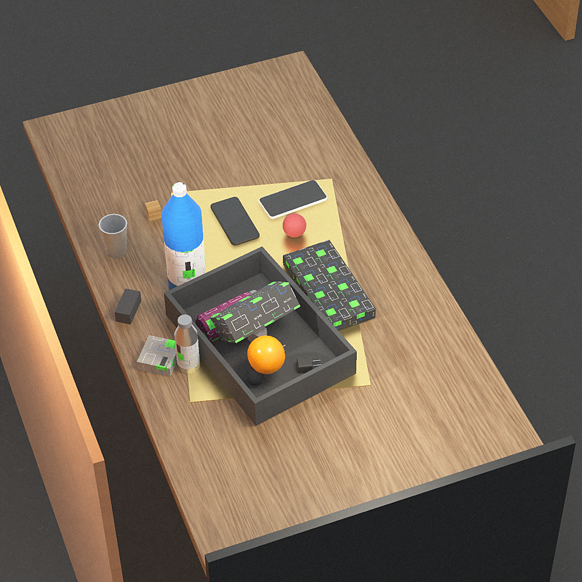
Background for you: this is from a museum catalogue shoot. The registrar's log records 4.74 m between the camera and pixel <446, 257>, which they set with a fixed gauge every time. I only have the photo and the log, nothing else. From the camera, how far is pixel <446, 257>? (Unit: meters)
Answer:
4.74 m
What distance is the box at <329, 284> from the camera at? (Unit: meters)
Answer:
3.76 m
